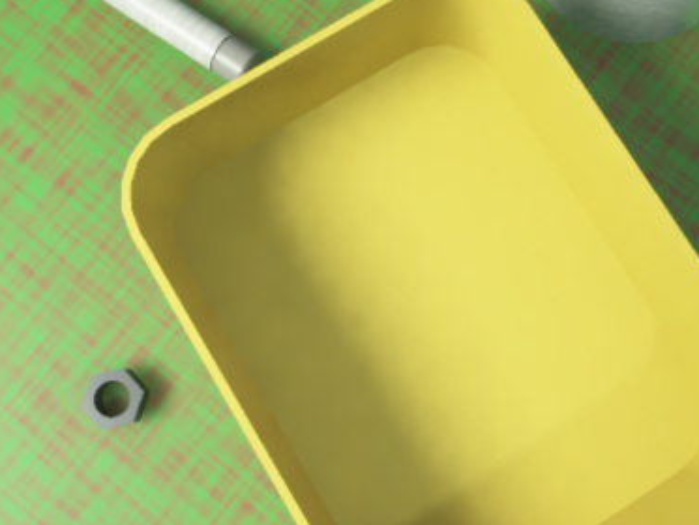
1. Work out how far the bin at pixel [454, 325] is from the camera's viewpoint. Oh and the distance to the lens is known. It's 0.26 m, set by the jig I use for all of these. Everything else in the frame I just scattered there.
0.26 m
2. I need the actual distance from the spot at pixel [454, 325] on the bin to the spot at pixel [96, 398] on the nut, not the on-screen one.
0.11 m
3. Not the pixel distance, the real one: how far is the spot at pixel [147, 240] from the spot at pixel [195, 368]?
0.058 m
